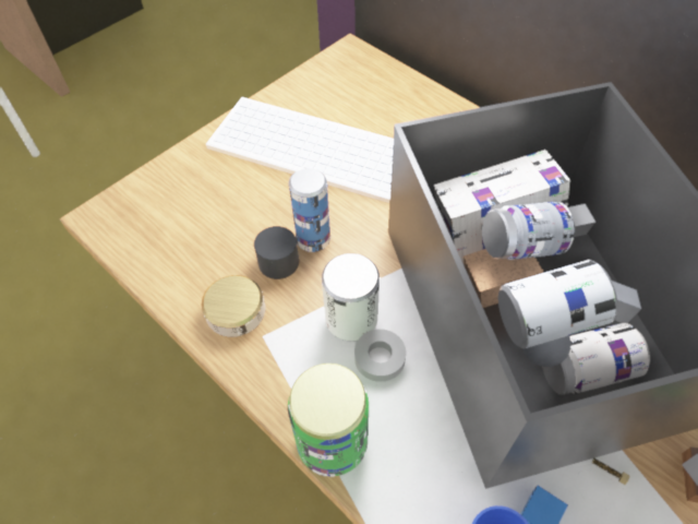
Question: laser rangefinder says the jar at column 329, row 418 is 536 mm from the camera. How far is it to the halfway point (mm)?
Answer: 268 mm

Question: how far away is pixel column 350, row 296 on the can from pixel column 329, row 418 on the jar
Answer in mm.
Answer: About 144 mm

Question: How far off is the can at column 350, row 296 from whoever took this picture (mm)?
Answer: About 636 mm

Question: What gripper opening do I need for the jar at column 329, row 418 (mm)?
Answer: About 70 mm

